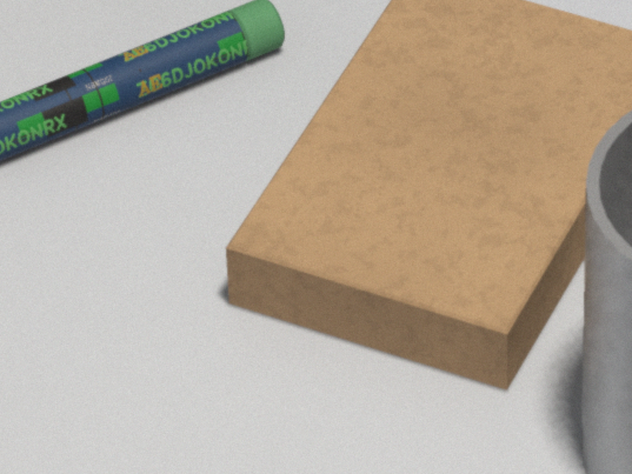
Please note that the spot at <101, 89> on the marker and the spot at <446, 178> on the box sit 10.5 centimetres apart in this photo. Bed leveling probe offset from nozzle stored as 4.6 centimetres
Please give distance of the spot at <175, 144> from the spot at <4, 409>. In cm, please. 10.7 centimetres
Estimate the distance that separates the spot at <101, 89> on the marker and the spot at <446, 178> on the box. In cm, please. 10.5 centimetres
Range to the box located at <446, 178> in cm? 116.4 centimetres
